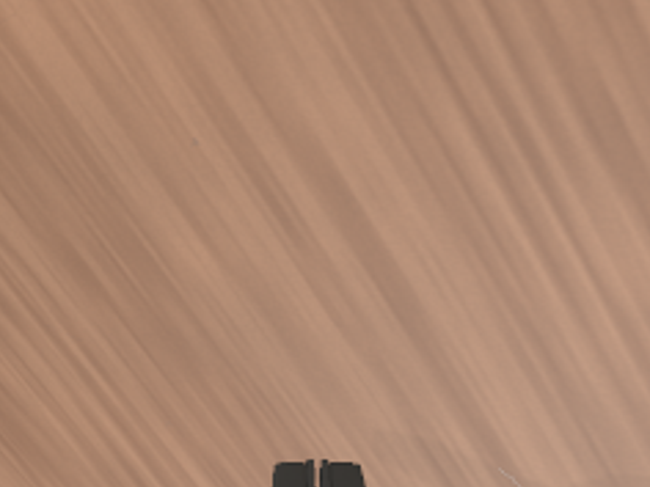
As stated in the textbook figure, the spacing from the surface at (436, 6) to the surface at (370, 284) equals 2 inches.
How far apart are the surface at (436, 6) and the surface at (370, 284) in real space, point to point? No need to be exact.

The straight-line distance between the surface at (436, 6) and the surface at (370, 284) is 2 inches.

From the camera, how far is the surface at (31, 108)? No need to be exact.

The z-distance from the camera to the surface at (31, 108) is 6 inches.

